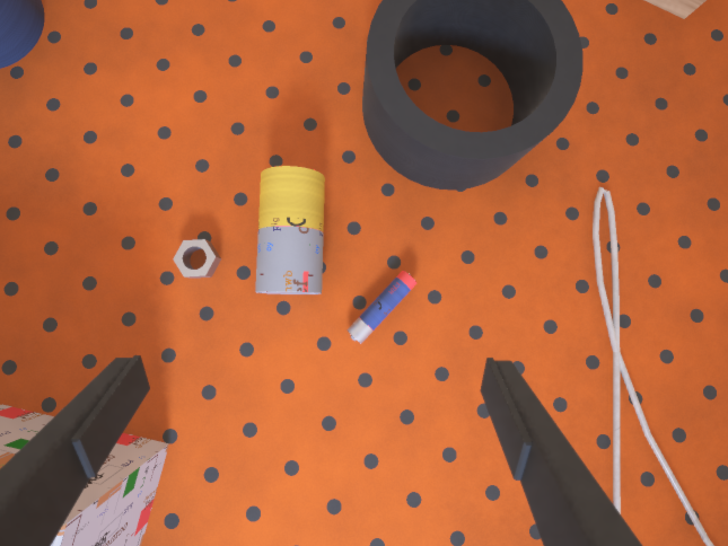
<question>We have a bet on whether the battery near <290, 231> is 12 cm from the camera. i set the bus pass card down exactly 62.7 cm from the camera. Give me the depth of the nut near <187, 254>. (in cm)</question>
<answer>21.2</answer>
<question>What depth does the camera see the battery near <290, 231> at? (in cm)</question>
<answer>18.8</answer>
